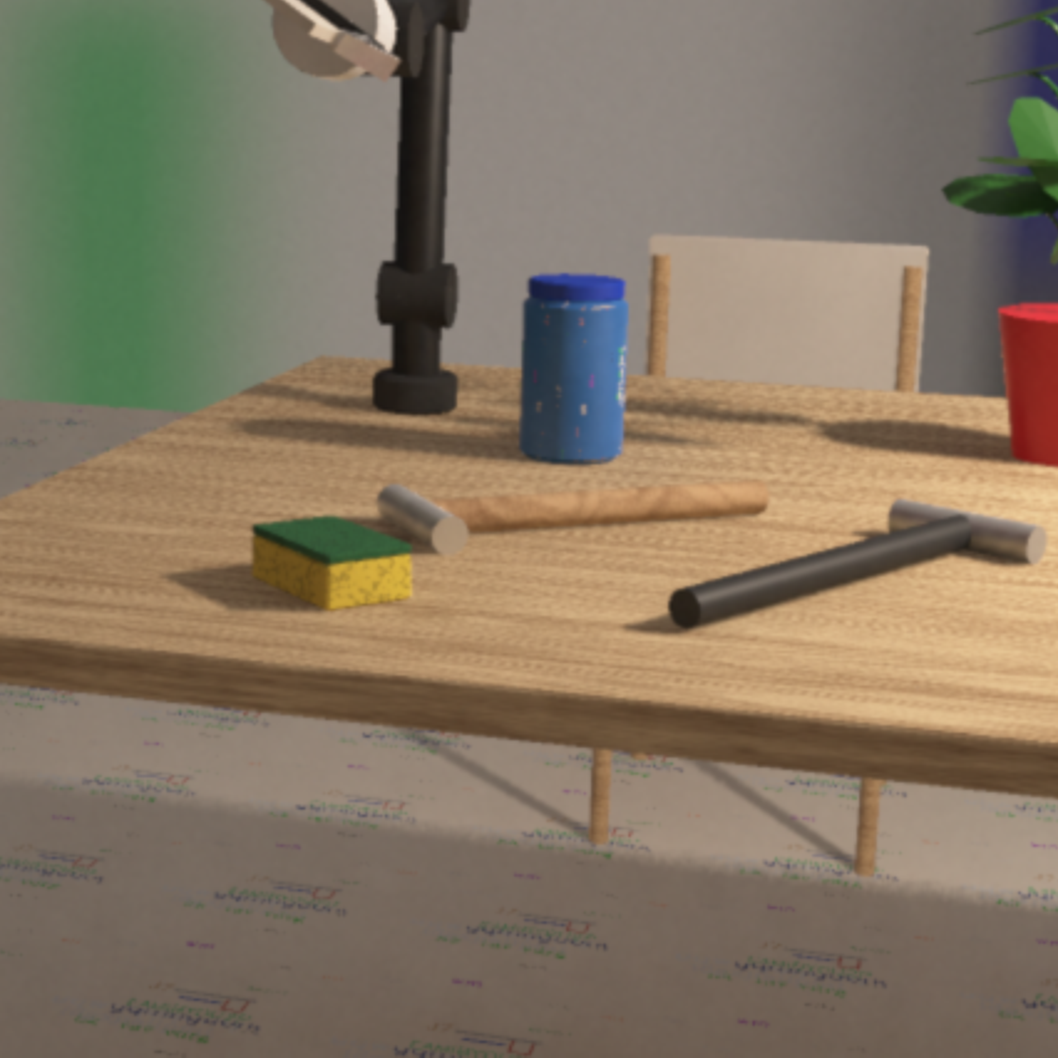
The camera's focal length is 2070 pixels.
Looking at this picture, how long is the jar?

About 0.5 feet, I think.

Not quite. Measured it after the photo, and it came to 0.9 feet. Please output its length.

0.9 feet end to end.

